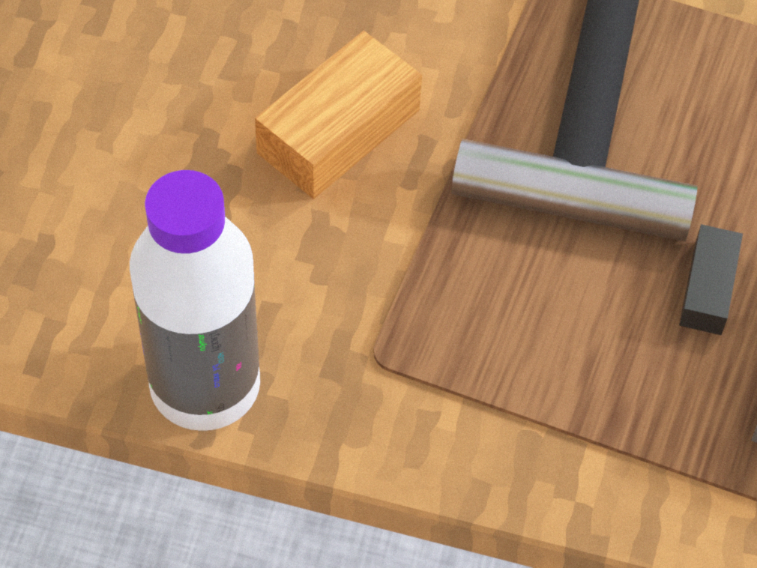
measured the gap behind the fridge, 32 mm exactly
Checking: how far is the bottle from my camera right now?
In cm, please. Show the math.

Actual size ≈ 4.8 cm
Edge pixels: (135, 304), (254, 296)
Size in the image = sqrt((254 - 135)^2 + (304 - 296)^2) = 119 px
Focal length ≈ 1840 px
Depth = focal length * actual size / size in the image = 1840 * 4.8 / 119 = 74.2 cm
